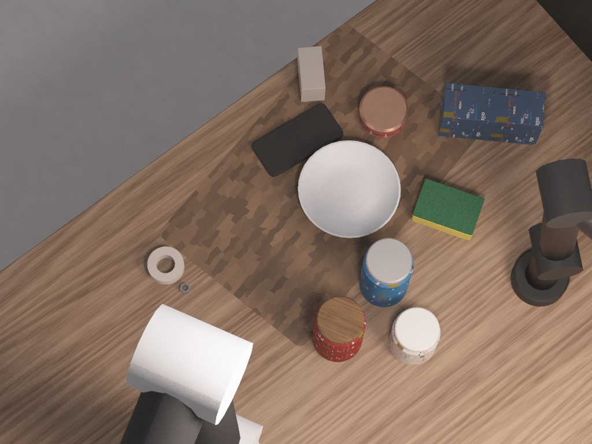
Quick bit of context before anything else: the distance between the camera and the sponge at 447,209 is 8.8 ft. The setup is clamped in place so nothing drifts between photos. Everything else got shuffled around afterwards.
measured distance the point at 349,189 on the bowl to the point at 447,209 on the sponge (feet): 0.6
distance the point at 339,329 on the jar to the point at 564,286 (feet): 1.3
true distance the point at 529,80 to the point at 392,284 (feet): 1.6
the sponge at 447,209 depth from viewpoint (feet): 8.8
